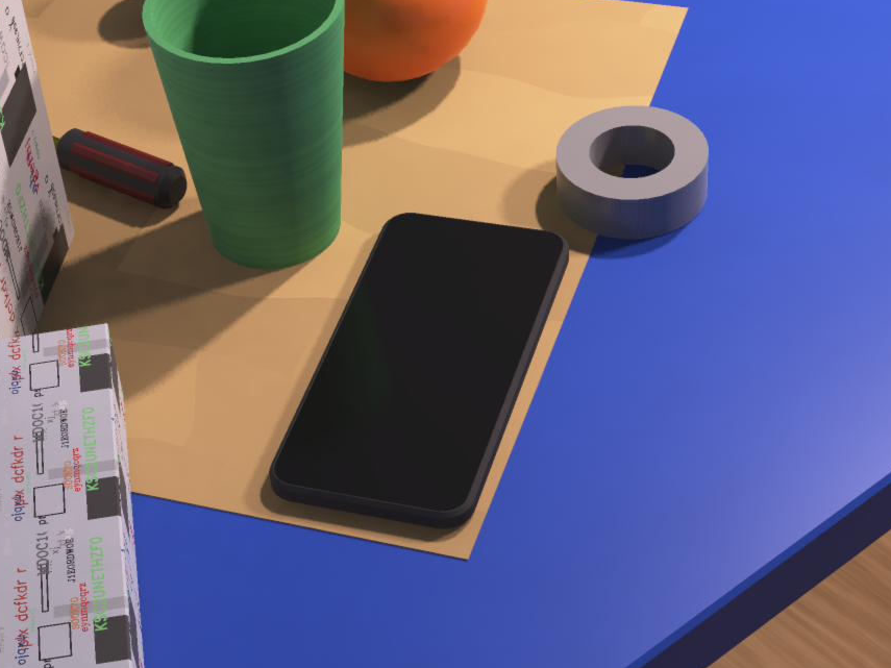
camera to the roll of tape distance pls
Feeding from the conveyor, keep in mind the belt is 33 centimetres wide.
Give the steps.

Physical size ~ 5.5 cm
Endpoints: (557, 171), (707, 171)
Apparent size = 707 - 557 = 150 px
Focal length ~ 2200 px
Distance = focal length * physical size / apparent size = 2200 * 5.5 / 150 = 80.7 cm
